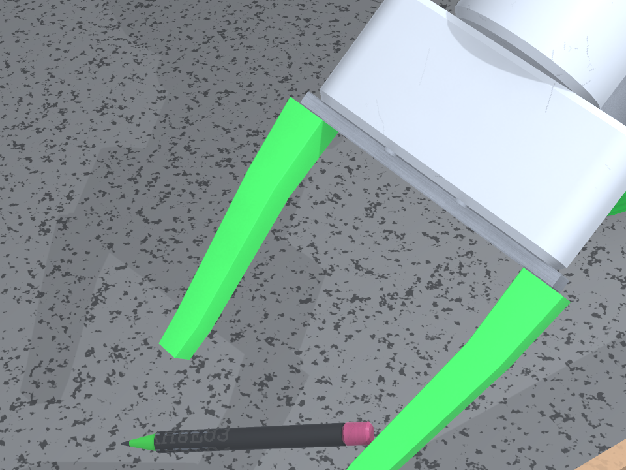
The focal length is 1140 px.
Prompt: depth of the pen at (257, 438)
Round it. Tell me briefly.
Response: 17 in from the camera.

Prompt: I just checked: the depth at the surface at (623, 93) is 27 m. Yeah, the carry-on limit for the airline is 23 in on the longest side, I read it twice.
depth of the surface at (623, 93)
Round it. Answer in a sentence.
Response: That 27 m doesn't fit this picture. I'd estimate 27 in.

